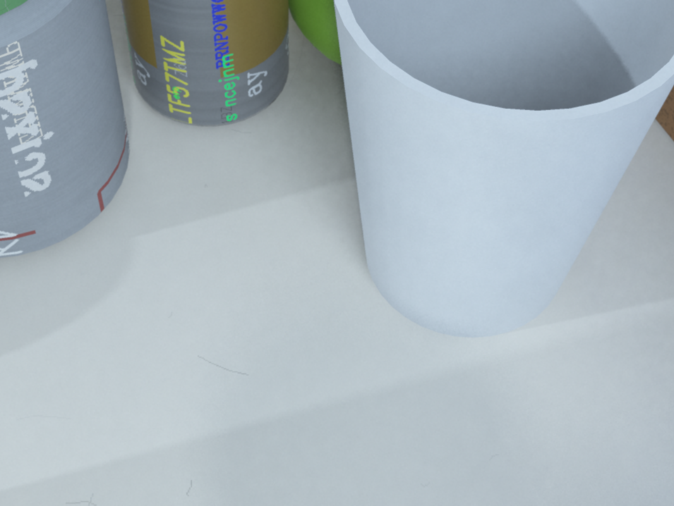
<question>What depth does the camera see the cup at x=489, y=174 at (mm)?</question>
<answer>286 millimetres</answer>
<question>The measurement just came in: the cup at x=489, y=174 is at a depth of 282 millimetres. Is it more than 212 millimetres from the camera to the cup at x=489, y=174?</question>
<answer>Yes</answer>
